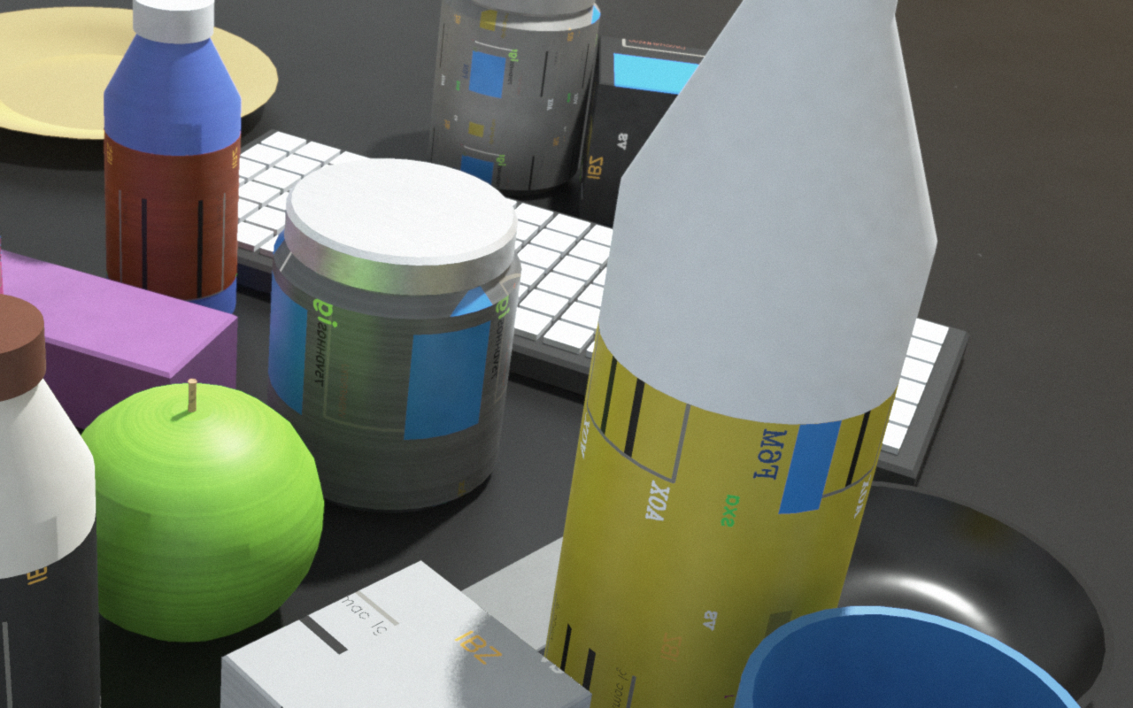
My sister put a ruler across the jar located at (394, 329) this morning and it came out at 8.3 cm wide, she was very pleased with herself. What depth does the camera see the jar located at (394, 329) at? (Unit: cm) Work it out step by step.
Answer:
Physical size = 8.3 cm, as given
Edges: (270, 324), (510, 348)
Apparent size = √((510 − 270)² + (348 − 324)²) = 241 px
Focal length ≈ 1600 px
Depth = focal length × physical size ÷ apparent size = 1600 × 8.3 ÷ 241 = 55.1 cm
